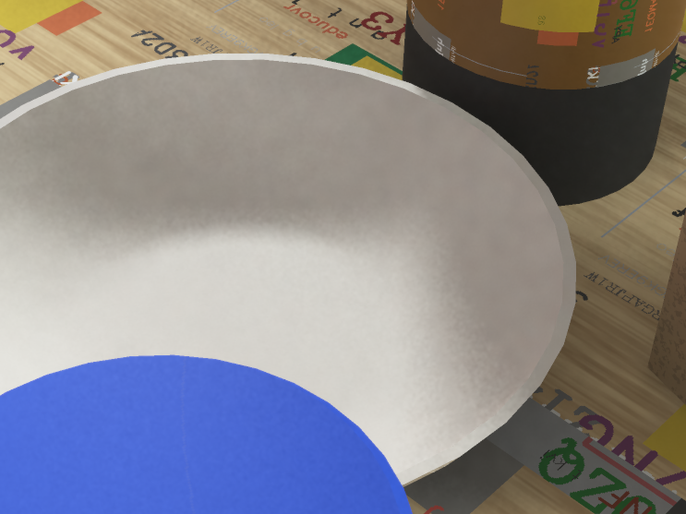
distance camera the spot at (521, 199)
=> 0.371 m
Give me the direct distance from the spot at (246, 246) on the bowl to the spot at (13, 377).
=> 0.075 m
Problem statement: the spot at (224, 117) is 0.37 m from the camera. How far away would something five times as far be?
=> 1.85 m
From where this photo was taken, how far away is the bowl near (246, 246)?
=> 0.356 m
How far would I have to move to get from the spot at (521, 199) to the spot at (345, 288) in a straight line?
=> 0.046 m
